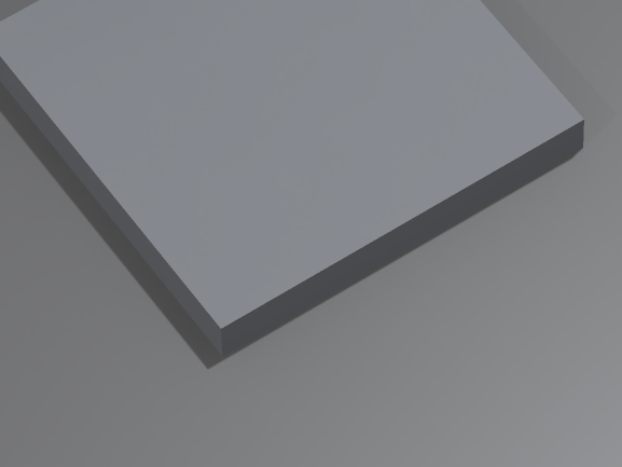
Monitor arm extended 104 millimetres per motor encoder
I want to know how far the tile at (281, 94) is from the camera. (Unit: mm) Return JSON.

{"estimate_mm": 872}

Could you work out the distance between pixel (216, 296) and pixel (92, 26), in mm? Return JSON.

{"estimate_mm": 52}

